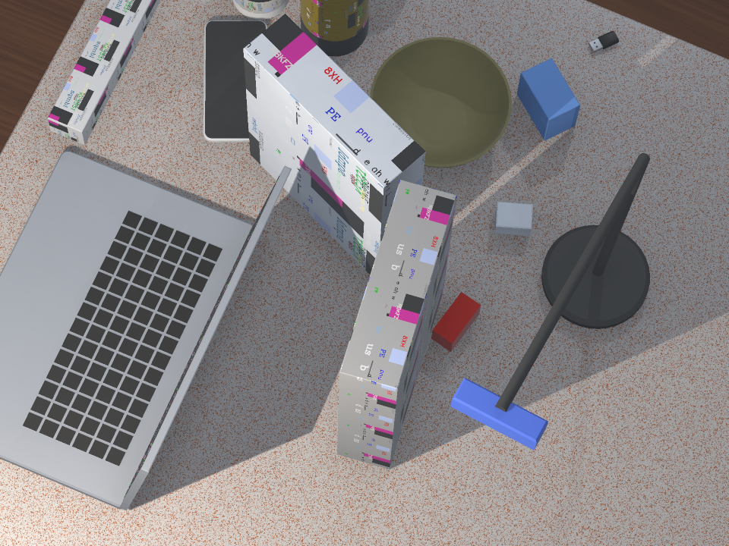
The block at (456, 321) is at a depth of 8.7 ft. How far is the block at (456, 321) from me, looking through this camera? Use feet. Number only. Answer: 8.7
